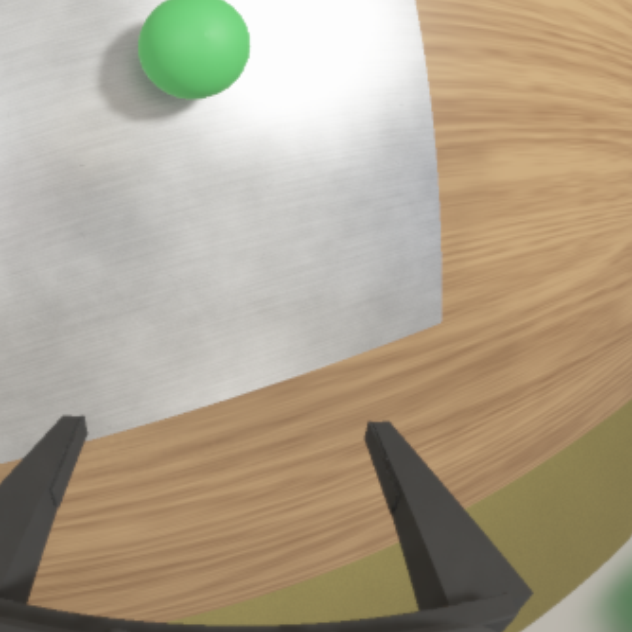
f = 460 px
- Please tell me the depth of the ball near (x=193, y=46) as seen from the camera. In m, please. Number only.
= 0.174
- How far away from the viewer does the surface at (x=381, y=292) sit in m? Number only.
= 0.338
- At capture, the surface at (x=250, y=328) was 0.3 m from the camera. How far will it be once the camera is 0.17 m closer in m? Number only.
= 0.13
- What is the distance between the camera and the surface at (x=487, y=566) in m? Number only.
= 0.087
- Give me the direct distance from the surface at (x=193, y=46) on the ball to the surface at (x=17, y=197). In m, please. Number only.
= 0.127
